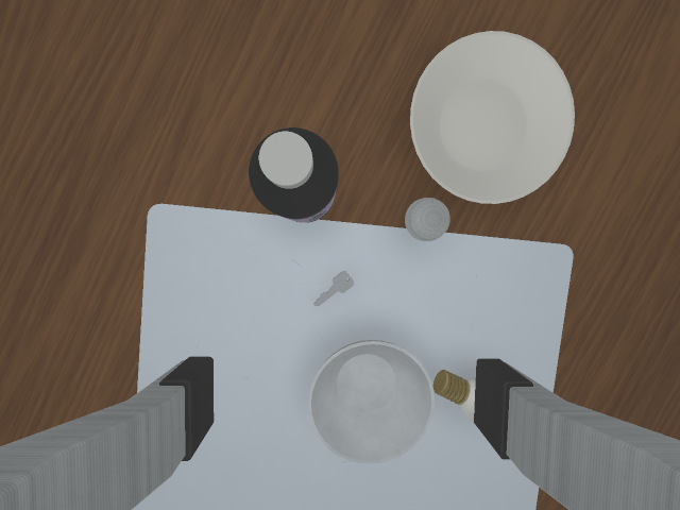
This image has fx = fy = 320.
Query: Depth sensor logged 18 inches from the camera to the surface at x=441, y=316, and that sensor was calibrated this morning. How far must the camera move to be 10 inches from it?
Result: Going by the figure you gave, it's 8 inches.
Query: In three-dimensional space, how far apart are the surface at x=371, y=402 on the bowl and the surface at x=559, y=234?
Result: Straight line: 14.4 inches.
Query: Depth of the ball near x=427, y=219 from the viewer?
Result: Depth: 15.3 inches.
